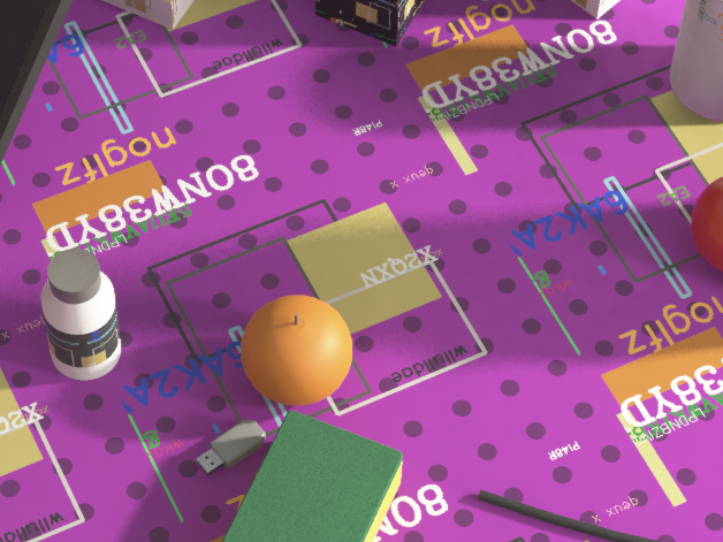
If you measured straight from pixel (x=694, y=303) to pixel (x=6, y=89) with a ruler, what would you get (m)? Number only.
0.44
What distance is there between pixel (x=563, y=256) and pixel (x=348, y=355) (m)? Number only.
0.17
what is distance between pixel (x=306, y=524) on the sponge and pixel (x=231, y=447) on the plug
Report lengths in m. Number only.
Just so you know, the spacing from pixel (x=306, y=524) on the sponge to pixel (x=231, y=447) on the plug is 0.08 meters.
0.08
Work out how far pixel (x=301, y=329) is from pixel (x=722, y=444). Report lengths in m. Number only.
0.26
